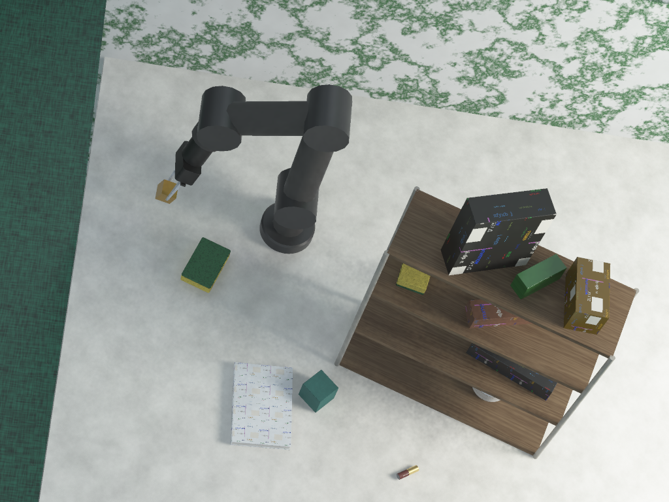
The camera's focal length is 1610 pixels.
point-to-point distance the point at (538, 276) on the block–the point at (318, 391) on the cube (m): 0.61
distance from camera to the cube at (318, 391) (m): 3.51
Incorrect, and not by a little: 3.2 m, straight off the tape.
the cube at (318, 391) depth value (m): 3.2
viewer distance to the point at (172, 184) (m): 3.32
